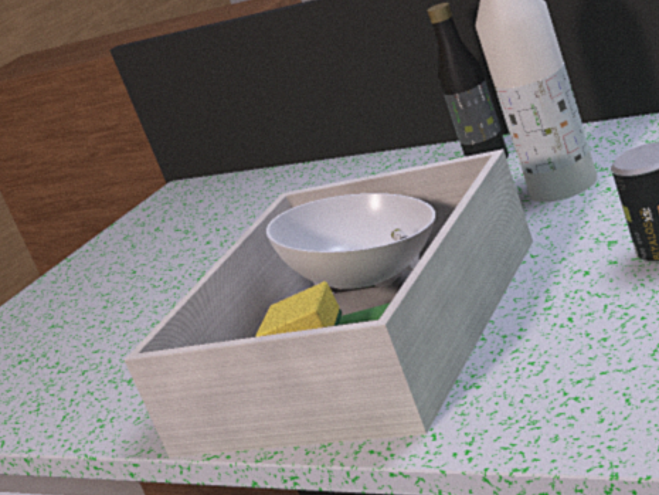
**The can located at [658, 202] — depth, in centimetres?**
~137 cm

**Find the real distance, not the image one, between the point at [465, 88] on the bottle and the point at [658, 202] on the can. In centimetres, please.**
~50 cm

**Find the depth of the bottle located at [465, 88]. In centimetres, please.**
~182 cm

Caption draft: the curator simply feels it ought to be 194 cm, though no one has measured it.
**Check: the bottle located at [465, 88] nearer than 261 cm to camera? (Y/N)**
Y

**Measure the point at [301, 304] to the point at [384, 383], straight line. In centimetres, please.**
~16 cm

